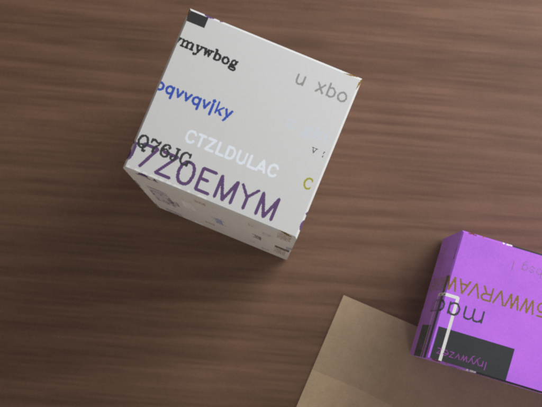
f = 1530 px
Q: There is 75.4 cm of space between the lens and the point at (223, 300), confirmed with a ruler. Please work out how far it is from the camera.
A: 75.4 cm
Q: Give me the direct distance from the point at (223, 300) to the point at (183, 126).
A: Approximately 20.8 cm
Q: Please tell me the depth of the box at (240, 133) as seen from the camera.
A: Approximately 56.1 cm
